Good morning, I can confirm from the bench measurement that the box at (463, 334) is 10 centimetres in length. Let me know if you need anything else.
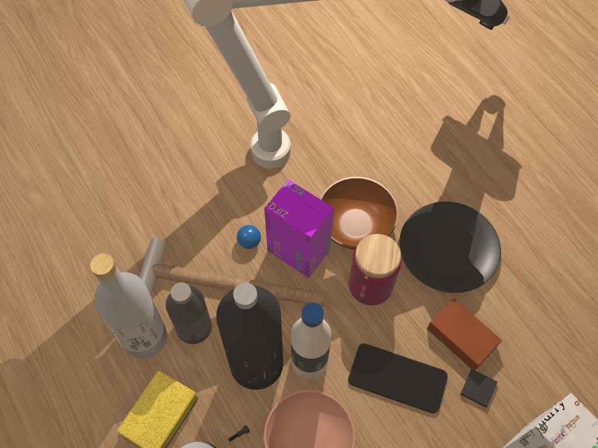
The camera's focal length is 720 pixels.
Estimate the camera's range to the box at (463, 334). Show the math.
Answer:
Actual span = 10.0 cm (as stated)
Opposite edges: (439, 312), (487, 355)
Span in the image = sqrt((487 - 439)^2 + (355 - 312)^2) = 64 px
Depth = focal length * actual span / span in the image = 720 * 10.0 / 64 = 112.5 cm
